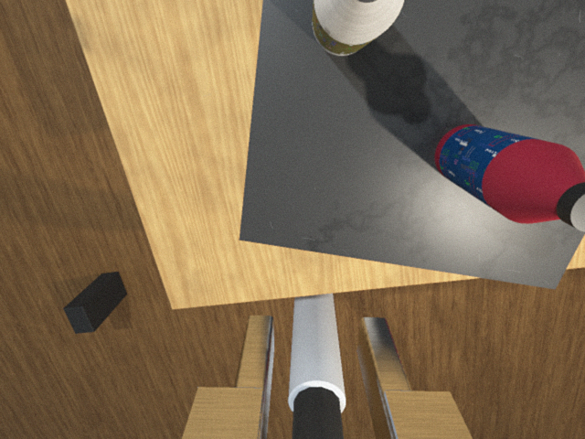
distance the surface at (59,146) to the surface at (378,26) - 57 in
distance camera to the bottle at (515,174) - 9.8 in
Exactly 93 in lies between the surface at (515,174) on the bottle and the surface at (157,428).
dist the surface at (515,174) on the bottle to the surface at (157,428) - 93 in
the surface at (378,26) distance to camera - 9.5 in
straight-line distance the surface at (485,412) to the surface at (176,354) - 67.5 in
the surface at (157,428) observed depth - 77.8 in
